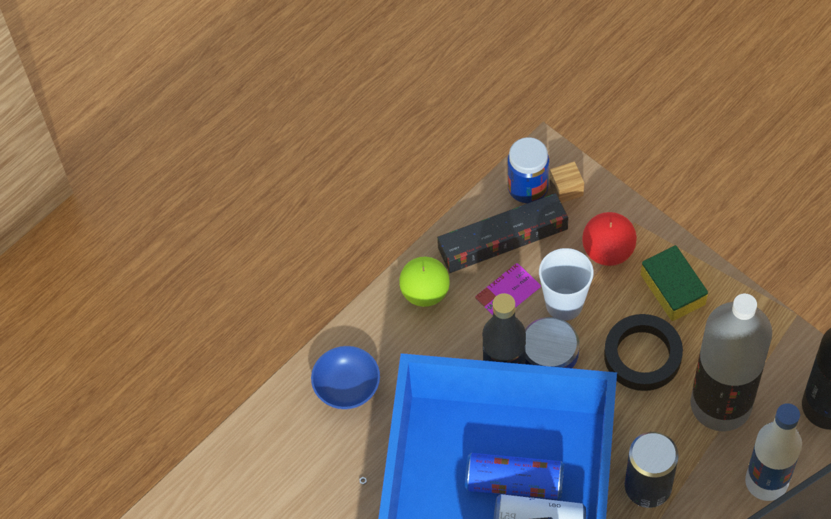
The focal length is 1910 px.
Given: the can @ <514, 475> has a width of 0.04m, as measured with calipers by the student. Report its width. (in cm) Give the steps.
Physical size ≈ 4.0 cm (as stated)
Answer: 4.0 cm
